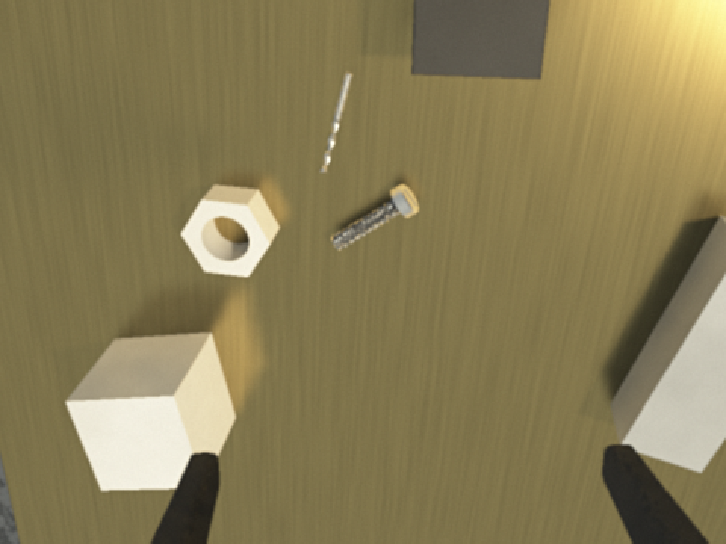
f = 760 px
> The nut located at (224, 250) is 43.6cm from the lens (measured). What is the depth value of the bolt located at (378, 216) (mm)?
It's 412 millimetres away.
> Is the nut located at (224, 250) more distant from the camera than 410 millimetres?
Yes
